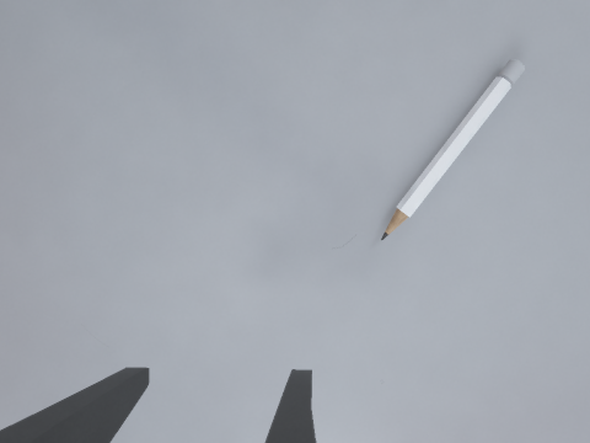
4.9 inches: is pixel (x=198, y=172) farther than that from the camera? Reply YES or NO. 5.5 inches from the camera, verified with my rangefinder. YES.
